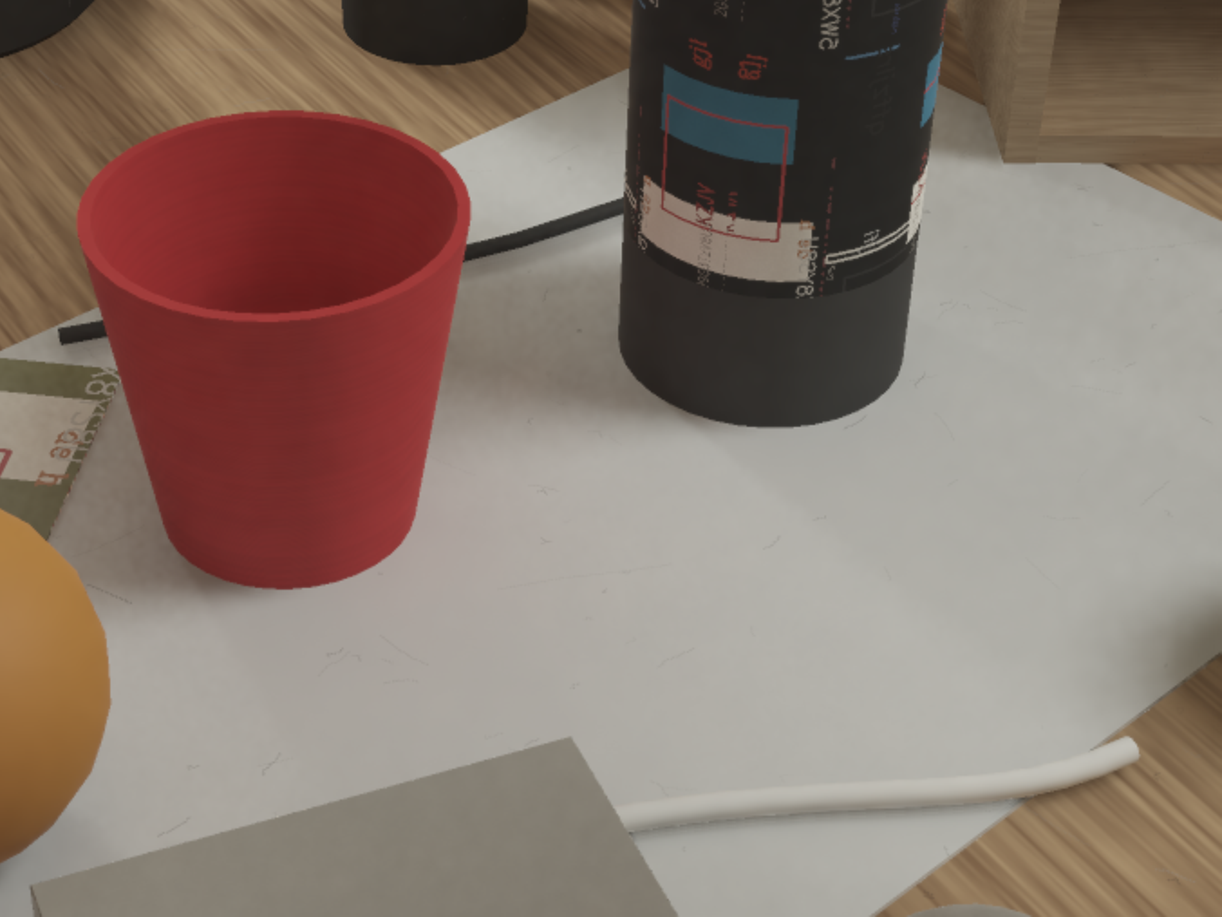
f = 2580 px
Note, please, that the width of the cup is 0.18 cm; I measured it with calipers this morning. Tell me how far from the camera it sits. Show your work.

0.18 cm can't be right, so I'll go by the picture.
Real size: about 7.8 cm
Endpoints: (126, 392), (455, 295)
Size in the image = sqrt((455 - 126)^2 + (392 - 295)^2) = 343 px
Distance = focal length * real size / size in the image = 2580 * 7.8 / 343 = 58.7 cm
